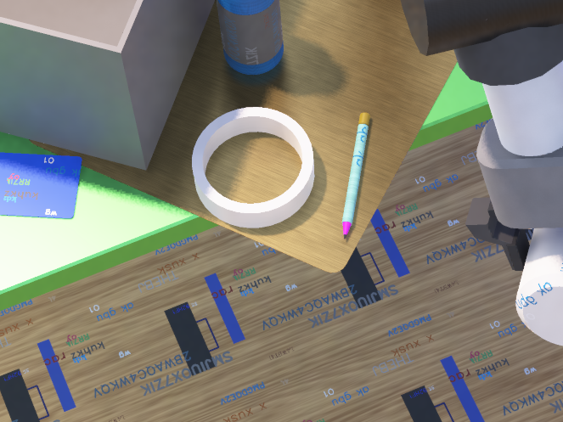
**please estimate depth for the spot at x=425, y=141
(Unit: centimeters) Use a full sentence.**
The spot at x=425, y=141 has a depth from the camera of 169 centimetres.

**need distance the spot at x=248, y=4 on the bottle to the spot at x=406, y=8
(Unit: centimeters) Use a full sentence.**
Taking depth into account, the spot at x=248, y=4 on the bottle and the spot at x=406, y=8 are 28 centimetres apart.

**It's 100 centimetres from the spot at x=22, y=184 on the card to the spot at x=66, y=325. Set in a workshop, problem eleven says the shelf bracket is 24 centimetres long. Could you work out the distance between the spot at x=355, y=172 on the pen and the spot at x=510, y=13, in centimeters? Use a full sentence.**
Measured in 3D, the distance from the spot at x=355, y=172 on the pen to the spot at x=510, y=13 is 40 centimetres.

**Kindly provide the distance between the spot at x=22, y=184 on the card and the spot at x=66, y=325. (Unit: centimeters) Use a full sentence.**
The distance from the spot at x=22, y=184 on the card to the spot at x=66, y=325 is 100 centimetres.

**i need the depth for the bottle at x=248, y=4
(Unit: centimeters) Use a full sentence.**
The bottle at x=248, y=4 has a depth from the camera of 170 centimetres.

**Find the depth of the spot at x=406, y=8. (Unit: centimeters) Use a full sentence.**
The spot at x=406, y=8 is at a depth of 142 centimetres.

